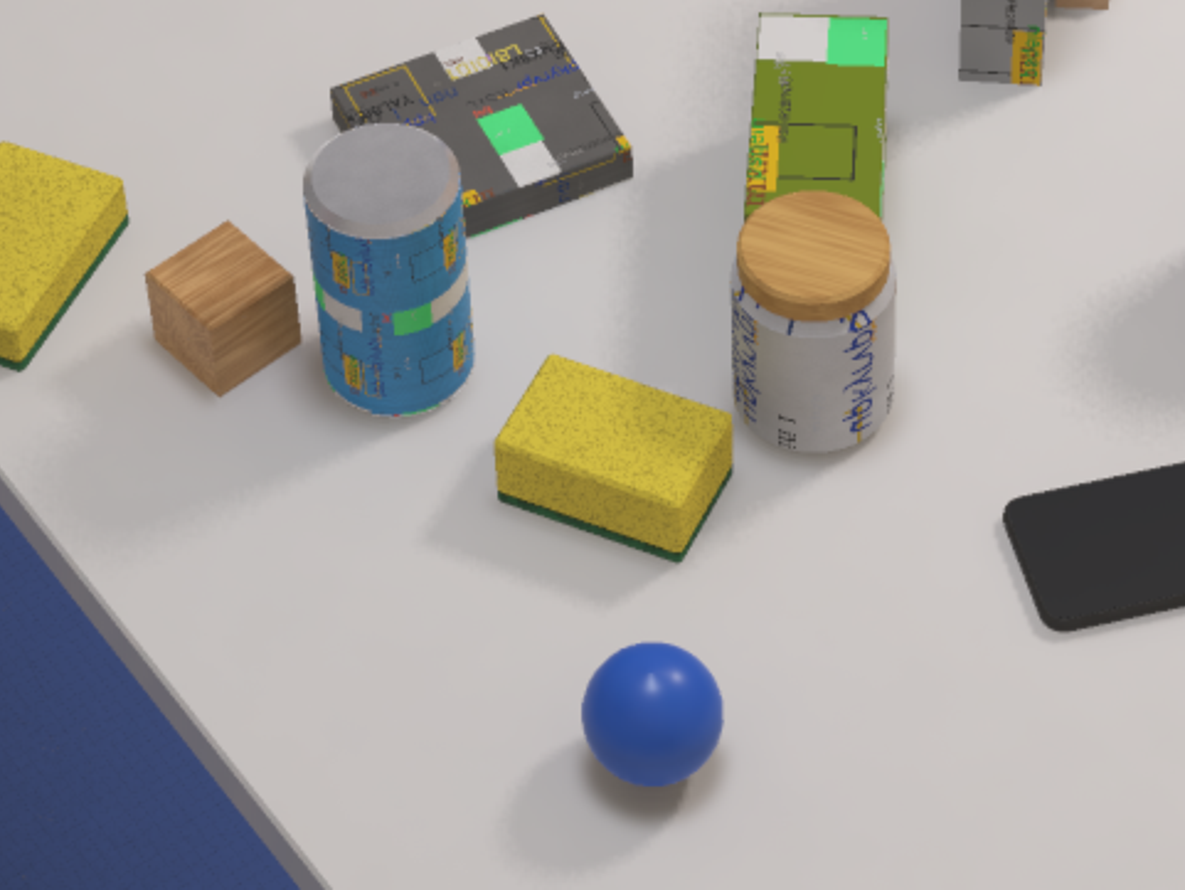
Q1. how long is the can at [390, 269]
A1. 0.13 m

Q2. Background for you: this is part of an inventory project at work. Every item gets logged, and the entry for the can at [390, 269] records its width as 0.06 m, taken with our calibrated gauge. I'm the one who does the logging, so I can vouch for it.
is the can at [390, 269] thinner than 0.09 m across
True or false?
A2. True

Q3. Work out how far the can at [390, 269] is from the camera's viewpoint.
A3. 1.68 m

